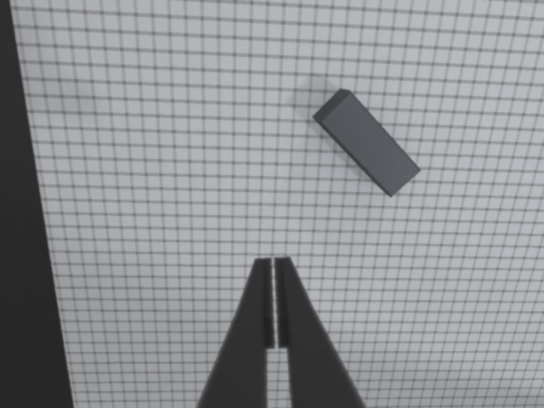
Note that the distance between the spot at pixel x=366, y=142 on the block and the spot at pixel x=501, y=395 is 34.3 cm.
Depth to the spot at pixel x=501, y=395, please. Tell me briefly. The depth is 42.6 cm.
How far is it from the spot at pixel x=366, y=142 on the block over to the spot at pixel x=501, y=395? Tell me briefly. Straight line: 34.3 cm.
